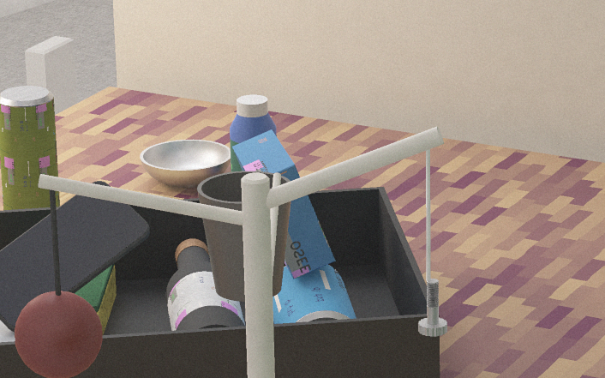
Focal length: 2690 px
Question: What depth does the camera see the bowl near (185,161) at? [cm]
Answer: 268 centimeters

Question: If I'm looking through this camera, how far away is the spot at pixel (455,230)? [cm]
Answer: 251 centimeters

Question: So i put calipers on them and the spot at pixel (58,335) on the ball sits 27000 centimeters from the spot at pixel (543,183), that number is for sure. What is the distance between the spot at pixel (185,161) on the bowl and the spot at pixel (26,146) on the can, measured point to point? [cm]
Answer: 24 centimeters

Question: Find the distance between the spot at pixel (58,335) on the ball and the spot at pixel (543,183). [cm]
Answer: It looks closer to 95 centimeters, so I'd double-check that 27000 centimeters.

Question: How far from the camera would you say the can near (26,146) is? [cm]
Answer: 248 centimeters

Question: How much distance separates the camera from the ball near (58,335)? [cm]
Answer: 177 centimeters

